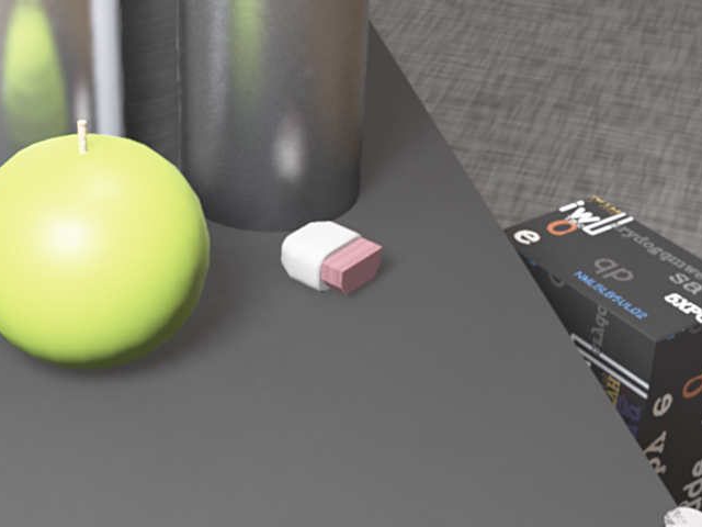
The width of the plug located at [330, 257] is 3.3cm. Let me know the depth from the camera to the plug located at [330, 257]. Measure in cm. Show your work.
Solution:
Actual size = 3.3 cm (from the question)
Edges: (286, 239), (371, 277)
Apparent size = sqrt((371 - 286)^2 + (277 - 239)^2) = 93 px
Focal length: about 1580 px
Distance from the camera = focal length * actual size / apparent size = 1580 * 3.3 / 93 = 56.1 cm
